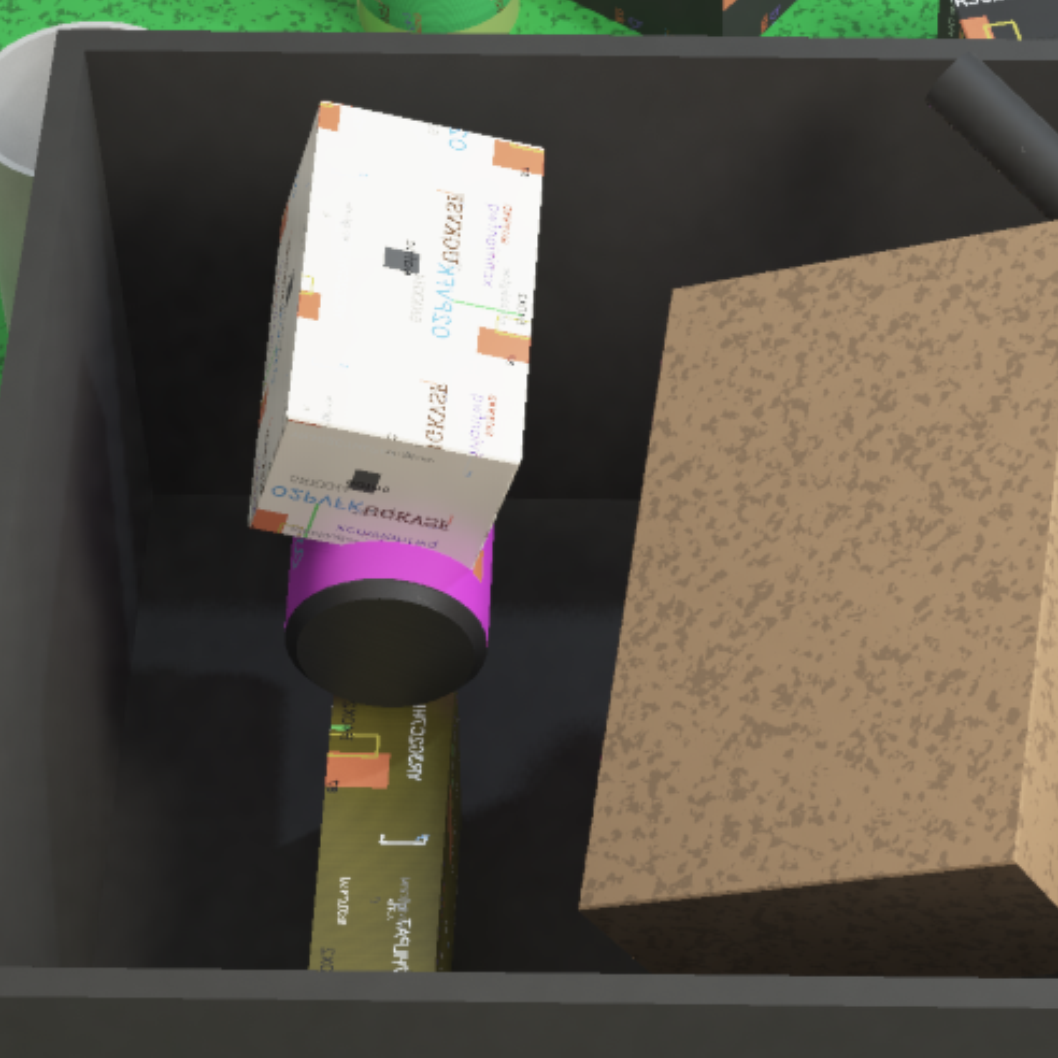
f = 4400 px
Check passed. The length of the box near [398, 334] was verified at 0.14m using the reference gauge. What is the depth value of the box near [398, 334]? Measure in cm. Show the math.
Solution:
True size ≈ 14.0 cm (as stated)
Edge pixels: (378, 541), (425, 124)
Size in the image = √((425 − 378)² + (541 − 124)²) = 420 px
Depth = focal length × true size ÷ size in the image = 4400 × 14.0 ÷ 420 = 146.7 cm
